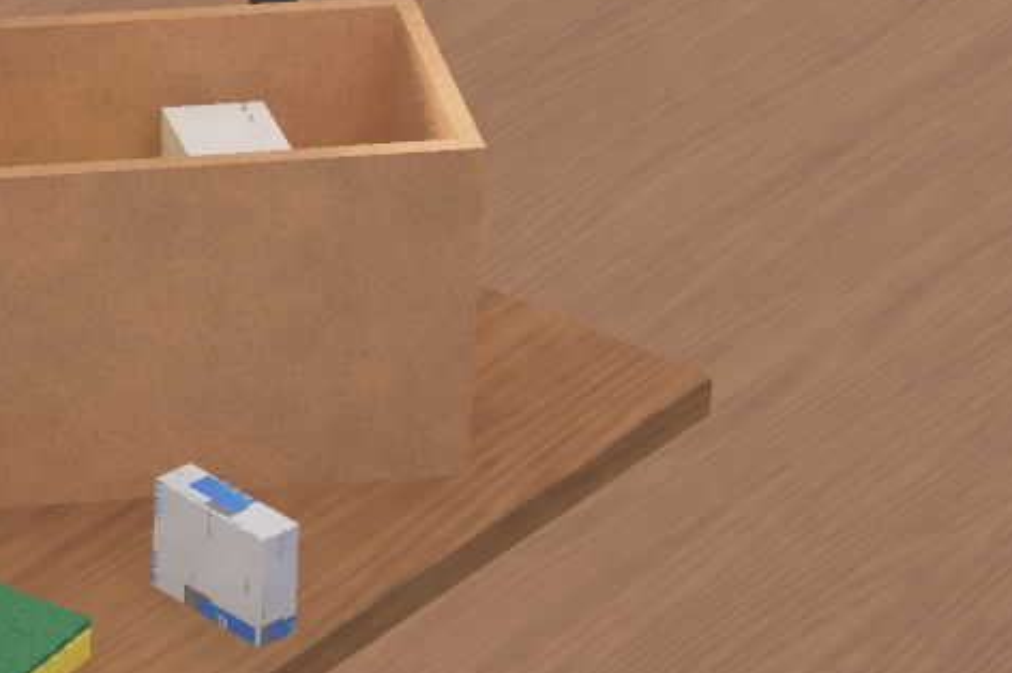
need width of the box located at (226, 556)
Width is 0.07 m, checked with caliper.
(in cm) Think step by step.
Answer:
True size = 7.0 cm (your figure)
Answer: 7.0 cm
